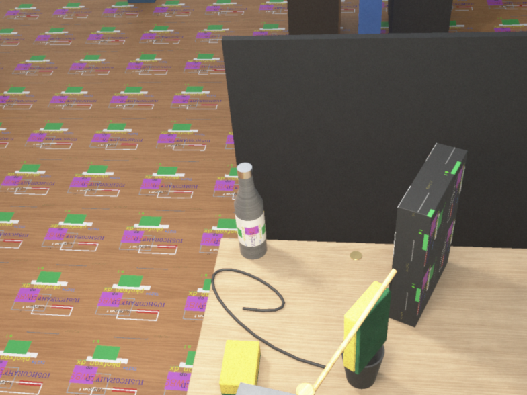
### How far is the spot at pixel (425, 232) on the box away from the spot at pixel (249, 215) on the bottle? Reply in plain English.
Straight line: 0.383 meters.

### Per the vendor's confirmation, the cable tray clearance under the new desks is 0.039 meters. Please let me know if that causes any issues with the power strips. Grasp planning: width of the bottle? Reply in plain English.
0.057 meters wide.

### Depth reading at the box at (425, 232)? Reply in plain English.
About 1.113 meters from the camera.

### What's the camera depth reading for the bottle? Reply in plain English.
Somewhere near 1.364 meters.

